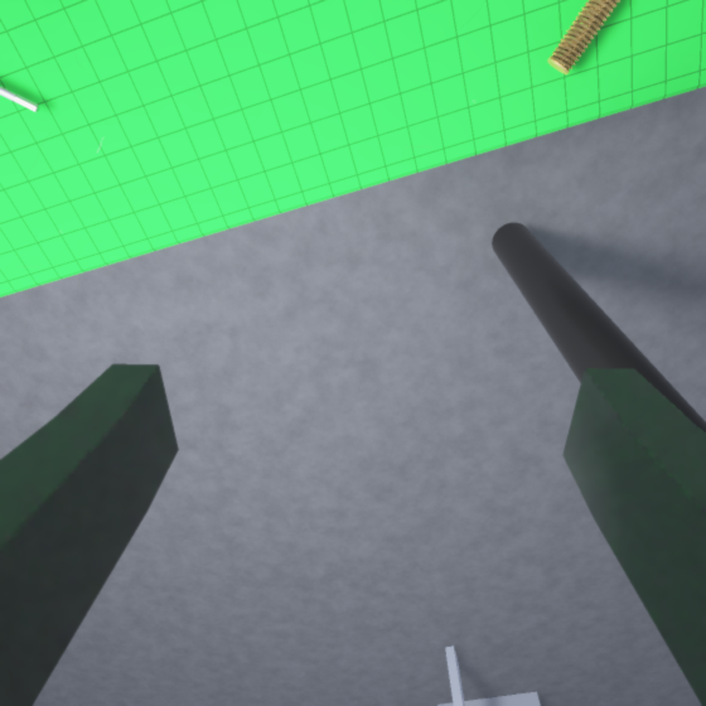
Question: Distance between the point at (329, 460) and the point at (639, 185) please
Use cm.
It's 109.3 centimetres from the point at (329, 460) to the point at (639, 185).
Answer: 109.3

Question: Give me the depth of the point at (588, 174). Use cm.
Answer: 112.8

